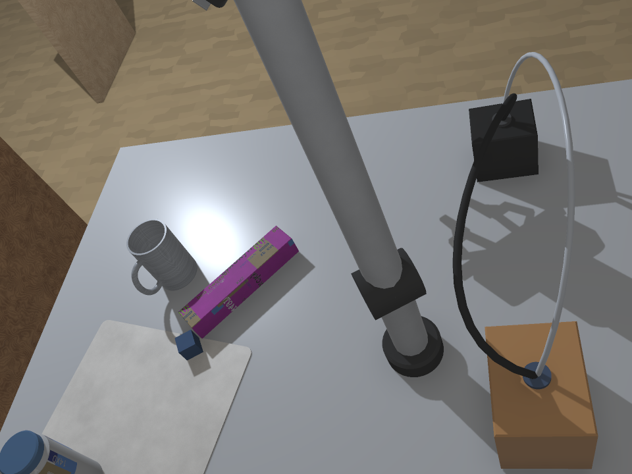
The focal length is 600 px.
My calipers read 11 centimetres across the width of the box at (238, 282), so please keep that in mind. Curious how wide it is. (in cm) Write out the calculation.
True size = 11.0 cm (from the question)
There's nothing to calculate: the width is 11.0 cm.
